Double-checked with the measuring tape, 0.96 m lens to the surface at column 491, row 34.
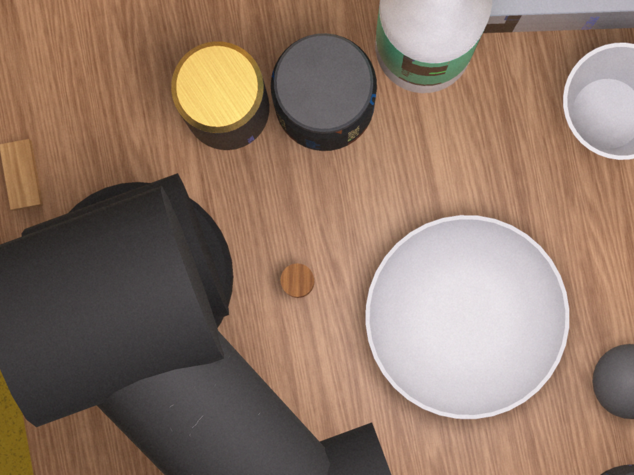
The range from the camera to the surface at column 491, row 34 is 0.96 m.
